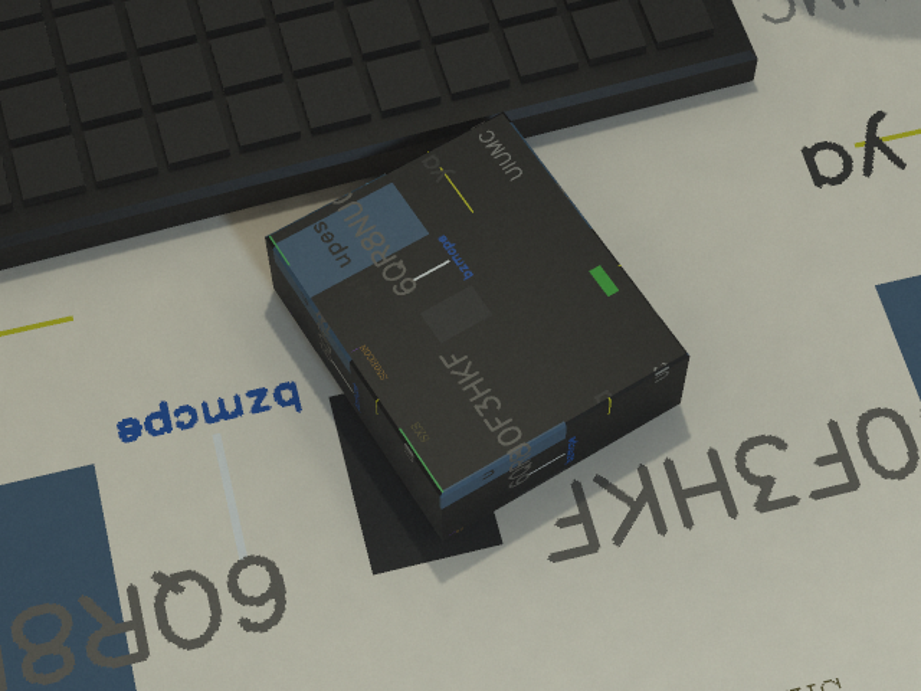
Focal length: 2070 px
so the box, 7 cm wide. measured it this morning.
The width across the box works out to 7 cm.
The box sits 48 cm from the camera.
